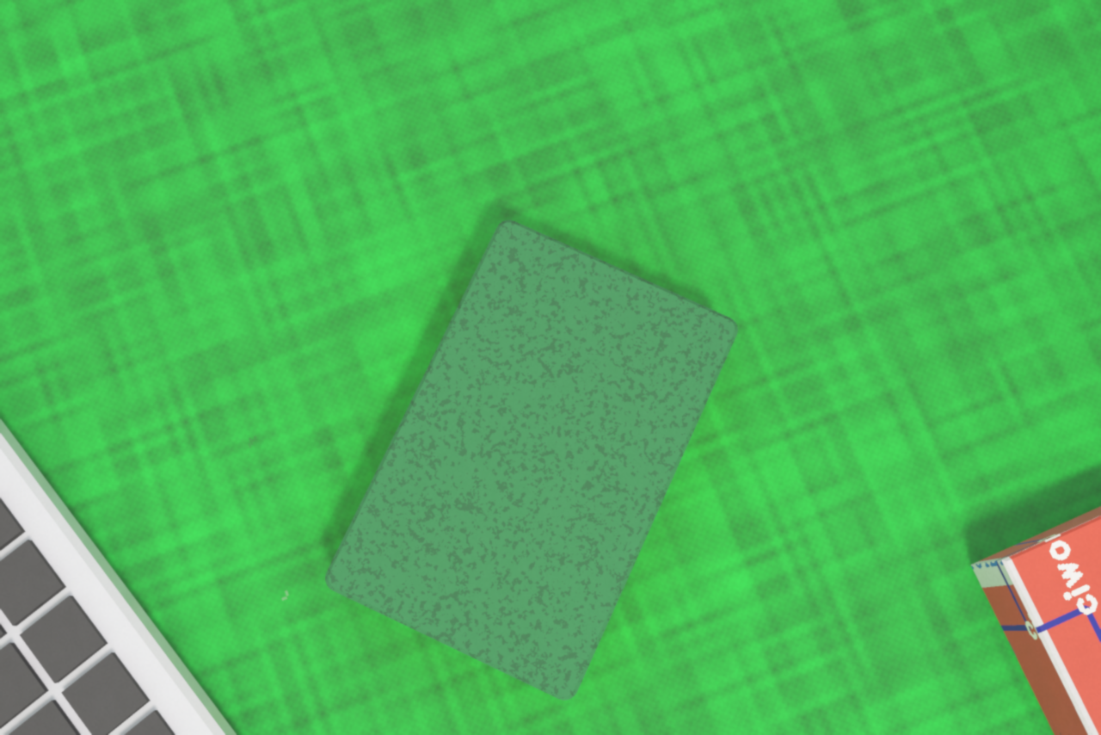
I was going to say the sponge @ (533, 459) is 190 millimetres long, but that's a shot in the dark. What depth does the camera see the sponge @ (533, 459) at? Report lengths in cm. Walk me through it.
Actual size ~ 10.9 cm
Opposite edges: (446, 644), (623, 269)
Size in the image = sqrt((623 - 446)**2 + (644 - 269)**2) = 415 px
Focal length ~ 1290 px
Depth = focal length * actual size / size in the image = 1290 * 10.9 / 415 = 33.9 cm
